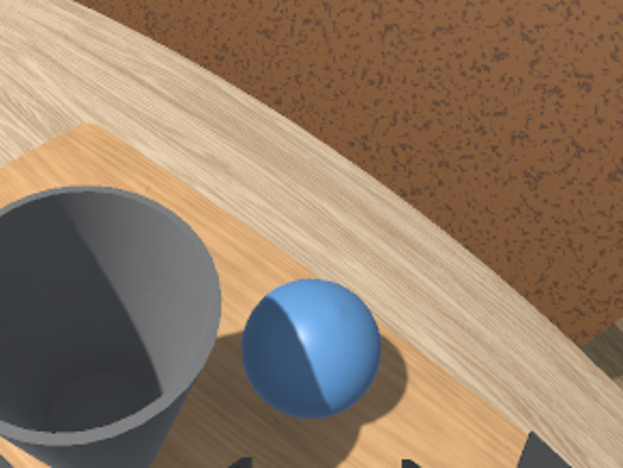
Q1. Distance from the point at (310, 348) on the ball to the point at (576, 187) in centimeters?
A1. 42.5

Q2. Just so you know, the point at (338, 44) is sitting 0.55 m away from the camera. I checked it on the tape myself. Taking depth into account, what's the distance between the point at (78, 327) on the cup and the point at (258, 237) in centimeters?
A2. 14.4

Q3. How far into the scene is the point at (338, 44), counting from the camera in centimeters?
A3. 55

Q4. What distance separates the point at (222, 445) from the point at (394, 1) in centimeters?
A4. 49.6

